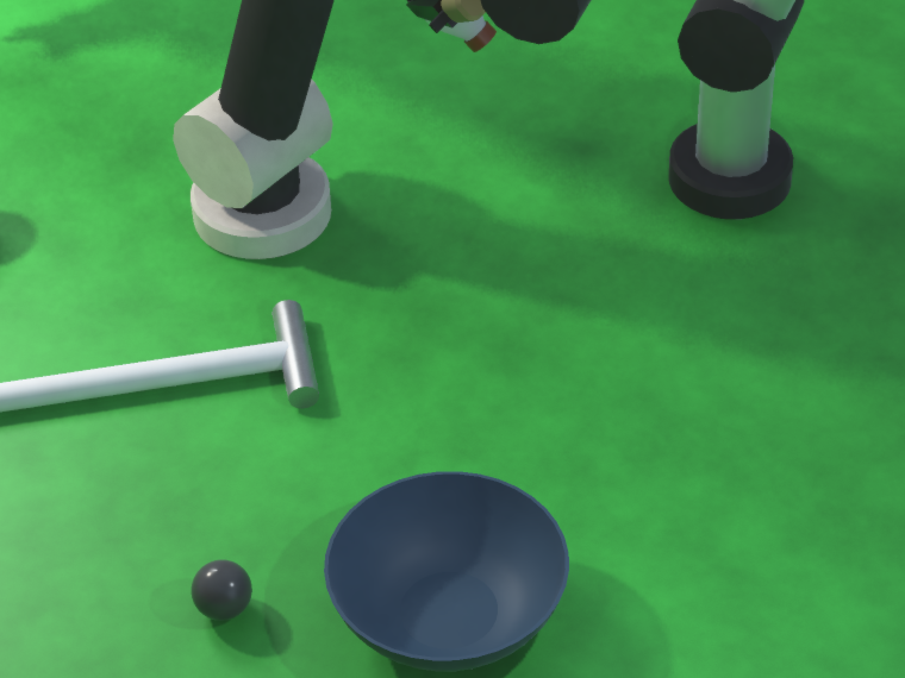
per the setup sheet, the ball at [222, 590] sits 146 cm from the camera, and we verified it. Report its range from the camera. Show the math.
Distance from the camera: about 146.0 cm (from the question)
There's nothing to calculate: the depth is 146.0 cm.
